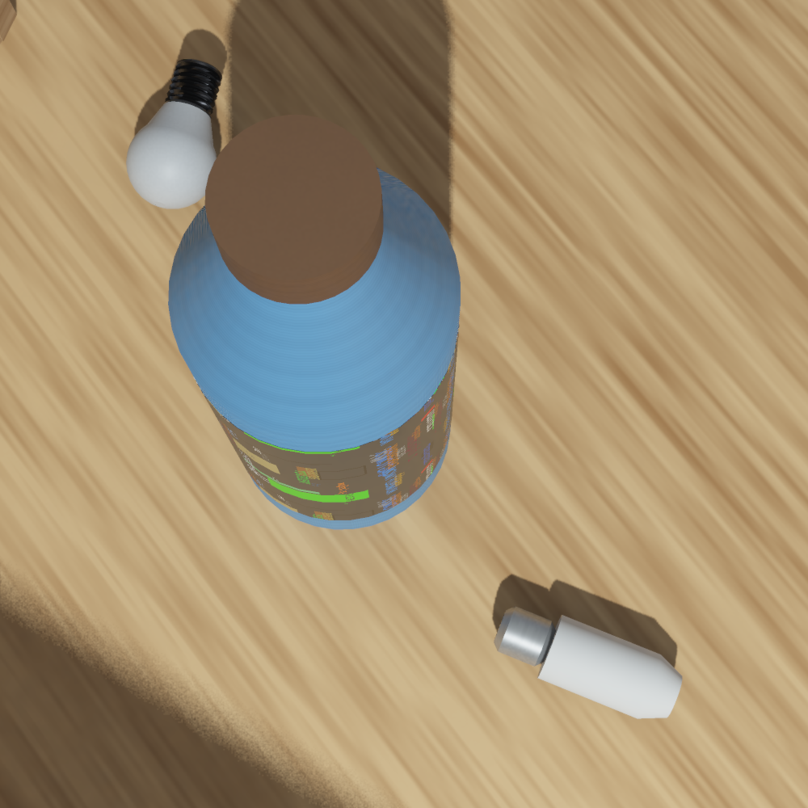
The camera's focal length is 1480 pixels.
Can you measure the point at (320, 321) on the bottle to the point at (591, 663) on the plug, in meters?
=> 0.149 meters
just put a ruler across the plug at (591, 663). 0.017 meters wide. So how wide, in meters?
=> 0.017 meters
